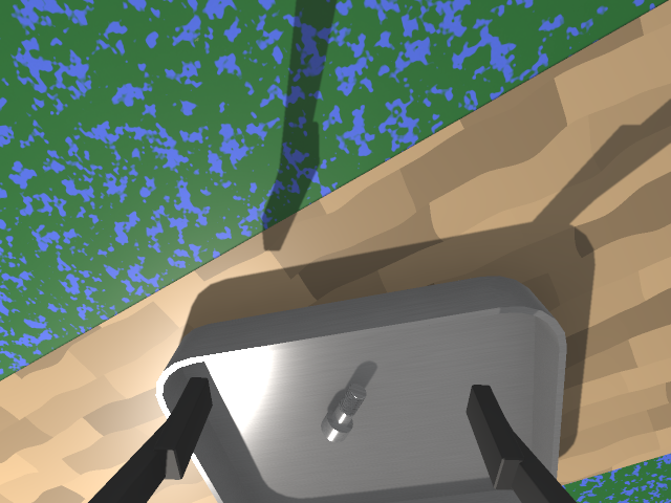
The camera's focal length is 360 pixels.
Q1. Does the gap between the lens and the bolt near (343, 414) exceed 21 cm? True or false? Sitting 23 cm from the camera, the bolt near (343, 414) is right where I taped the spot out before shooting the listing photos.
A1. true

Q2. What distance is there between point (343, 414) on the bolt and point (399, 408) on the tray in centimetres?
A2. 4

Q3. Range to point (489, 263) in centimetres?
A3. 20

